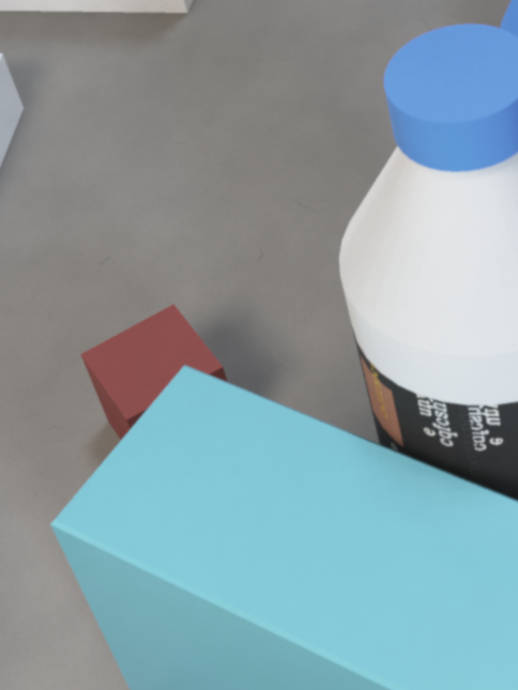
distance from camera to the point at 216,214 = 0.578m
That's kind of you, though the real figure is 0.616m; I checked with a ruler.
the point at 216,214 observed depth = 0.616m
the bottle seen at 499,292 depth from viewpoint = 0.387m
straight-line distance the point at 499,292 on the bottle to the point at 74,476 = 0.203m
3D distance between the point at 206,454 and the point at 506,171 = 0.105m
